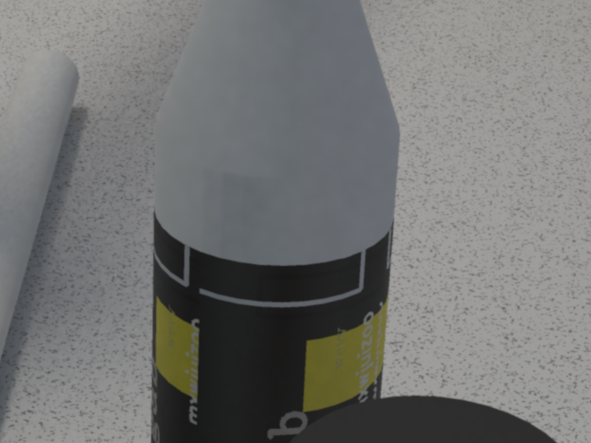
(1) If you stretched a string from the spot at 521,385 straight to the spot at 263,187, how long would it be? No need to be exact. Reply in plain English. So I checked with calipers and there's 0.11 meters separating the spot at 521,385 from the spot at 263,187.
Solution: 0.11 meters
